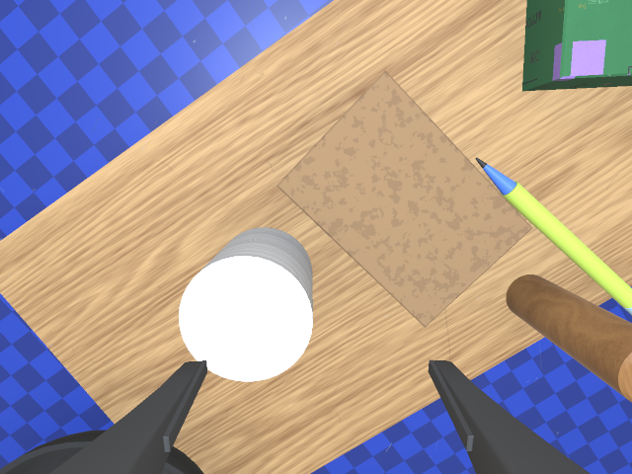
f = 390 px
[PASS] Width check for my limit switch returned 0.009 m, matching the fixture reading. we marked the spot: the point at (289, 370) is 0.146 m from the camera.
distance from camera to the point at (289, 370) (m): 0.146
